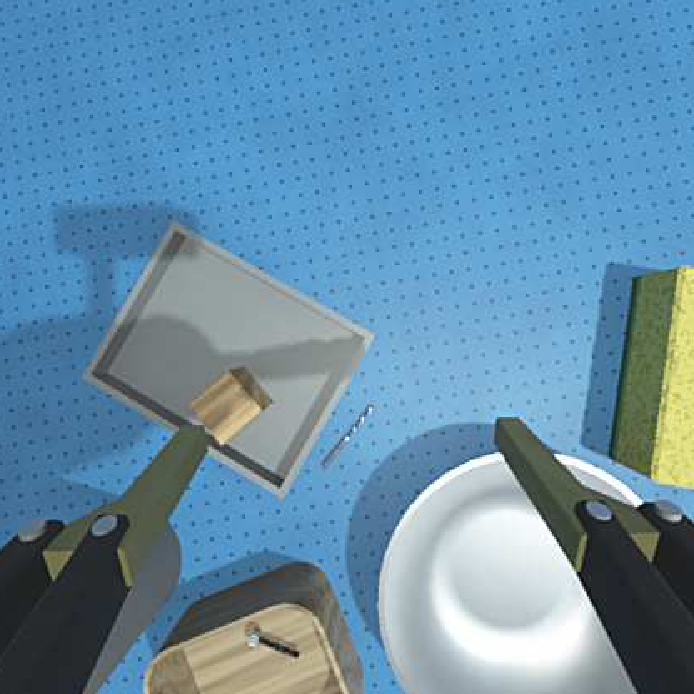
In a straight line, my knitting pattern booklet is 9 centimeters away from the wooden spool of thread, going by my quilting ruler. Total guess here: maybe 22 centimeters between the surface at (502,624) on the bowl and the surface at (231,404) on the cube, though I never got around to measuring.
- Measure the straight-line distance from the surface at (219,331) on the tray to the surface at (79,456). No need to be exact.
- 12 centimeters
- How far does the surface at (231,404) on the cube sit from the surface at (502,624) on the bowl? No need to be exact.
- 20 centimeters
